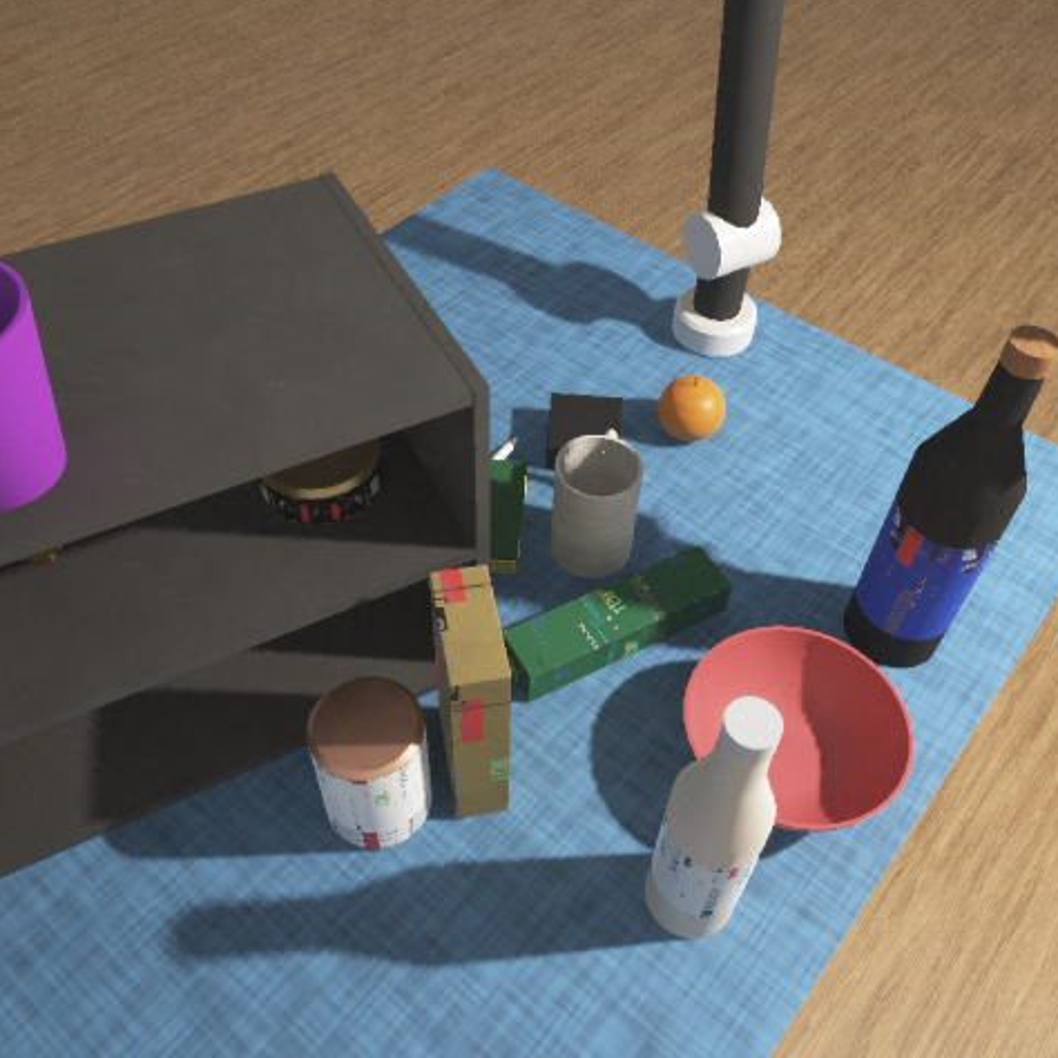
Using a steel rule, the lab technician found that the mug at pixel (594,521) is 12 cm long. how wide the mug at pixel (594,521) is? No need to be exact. 7 cm wide.
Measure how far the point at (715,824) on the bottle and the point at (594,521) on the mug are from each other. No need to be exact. Straight line: 31 cm.
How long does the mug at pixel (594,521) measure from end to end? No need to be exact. It's 12 cm long.
